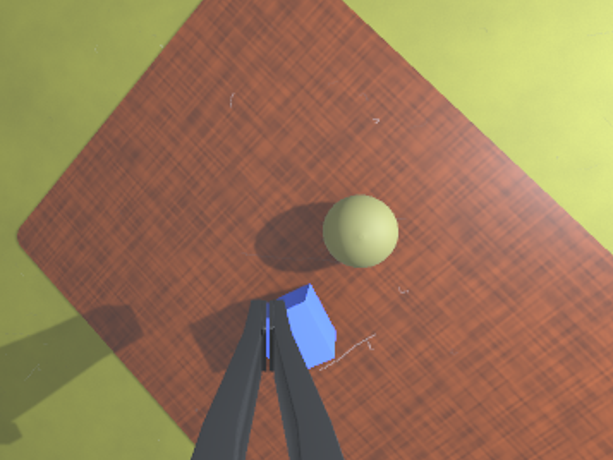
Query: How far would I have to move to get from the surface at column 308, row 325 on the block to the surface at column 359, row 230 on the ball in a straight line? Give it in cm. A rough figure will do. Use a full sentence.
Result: The direct distance between the surface at column 308, row 325 on the block and the surface at column 359, row 230 on the ball works out to 6cm.
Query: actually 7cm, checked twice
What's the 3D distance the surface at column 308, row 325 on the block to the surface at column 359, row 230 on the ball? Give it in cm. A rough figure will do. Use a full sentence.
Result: The direct distance between the surface at column 308, row 325 on the block and the surface at column 359, row 230 on the ball works out to 7cm.
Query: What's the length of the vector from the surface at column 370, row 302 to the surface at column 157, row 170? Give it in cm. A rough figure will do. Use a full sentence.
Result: In the real scene, the surface at column 370, row 302 and the surface at column 157, row 170 are separated by 19cm, point to point.
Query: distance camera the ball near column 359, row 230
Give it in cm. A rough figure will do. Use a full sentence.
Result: Seen from the camera, the ball near column 359, row 230 lies at a depth of 21cm.
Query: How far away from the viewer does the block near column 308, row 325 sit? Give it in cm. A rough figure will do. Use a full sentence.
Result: The block near column 308, row 325 is at a depth of 23cm.
